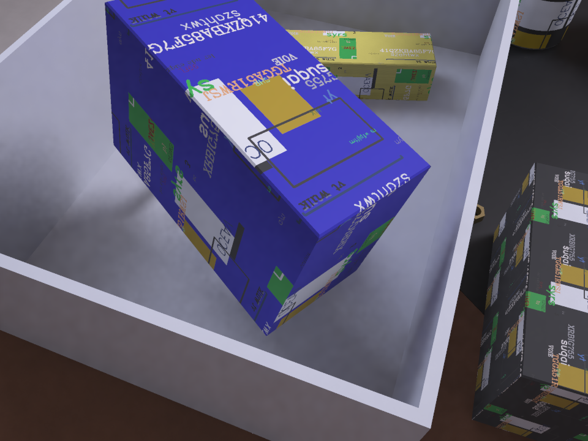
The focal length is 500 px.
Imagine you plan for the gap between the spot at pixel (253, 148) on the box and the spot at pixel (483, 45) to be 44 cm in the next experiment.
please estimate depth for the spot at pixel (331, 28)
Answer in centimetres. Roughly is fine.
48 cm.
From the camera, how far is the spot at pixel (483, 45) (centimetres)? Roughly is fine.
45 cm.
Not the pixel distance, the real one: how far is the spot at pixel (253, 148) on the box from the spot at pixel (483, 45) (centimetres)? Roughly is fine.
35 cm.
